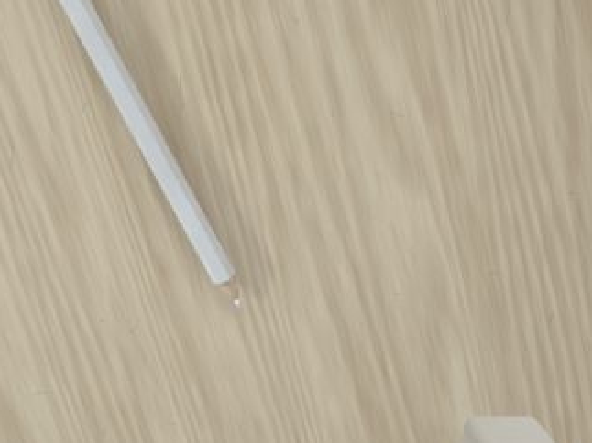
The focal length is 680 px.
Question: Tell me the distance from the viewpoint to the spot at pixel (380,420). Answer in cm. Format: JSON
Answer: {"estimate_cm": 26.2}

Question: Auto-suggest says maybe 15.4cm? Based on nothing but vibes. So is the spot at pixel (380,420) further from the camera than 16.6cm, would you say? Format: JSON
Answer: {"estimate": true}

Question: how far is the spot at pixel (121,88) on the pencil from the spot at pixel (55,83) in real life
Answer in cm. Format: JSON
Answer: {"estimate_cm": 2.4}

